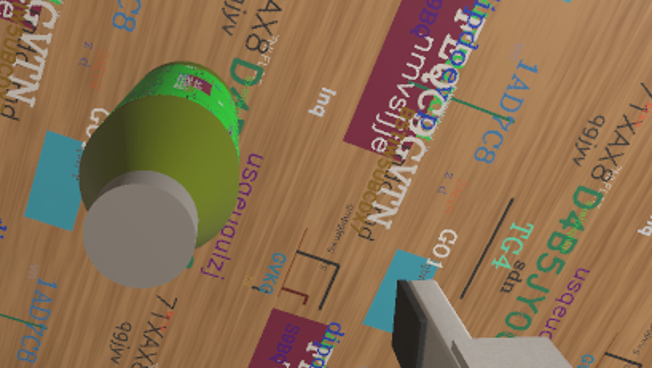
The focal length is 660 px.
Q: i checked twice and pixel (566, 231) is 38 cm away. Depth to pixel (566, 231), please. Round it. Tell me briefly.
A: 38 cm.
